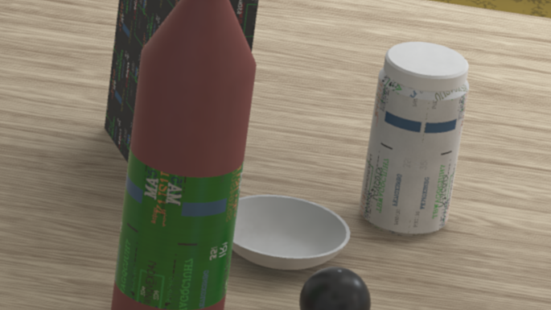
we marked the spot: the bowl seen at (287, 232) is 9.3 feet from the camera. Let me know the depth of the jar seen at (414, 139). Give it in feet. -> 9.3 feet
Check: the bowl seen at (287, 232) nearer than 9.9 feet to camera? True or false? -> true
